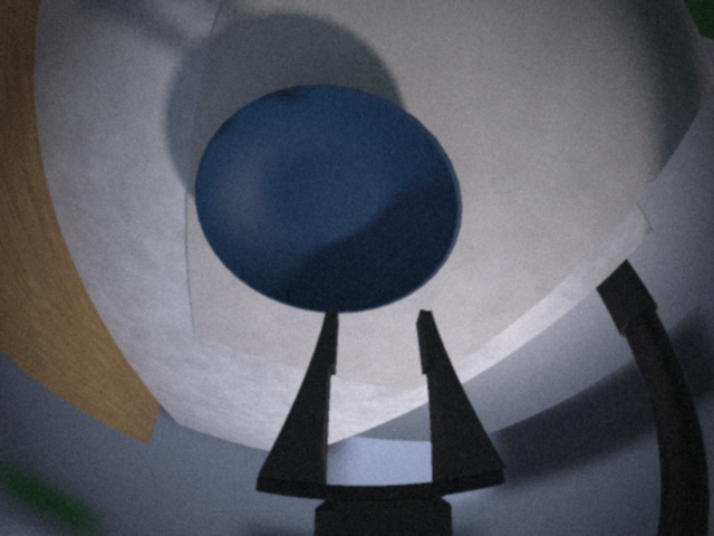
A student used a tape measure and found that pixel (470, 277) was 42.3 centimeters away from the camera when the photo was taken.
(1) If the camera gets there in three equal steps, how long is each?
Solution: It works out to 14.1 centimeters.
